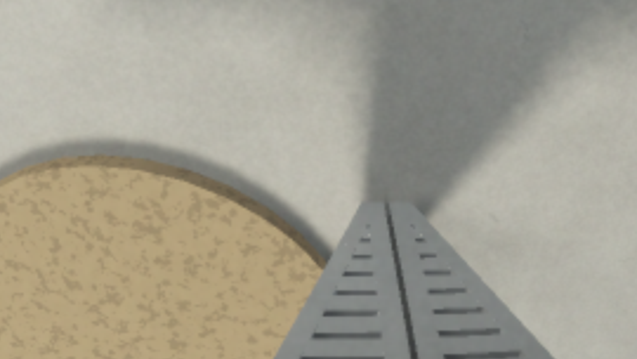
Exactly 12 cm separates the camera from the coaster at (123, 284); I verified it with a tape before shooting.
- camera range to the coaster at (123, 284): 12 cm.
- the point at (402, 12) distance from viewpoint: 9 cm.
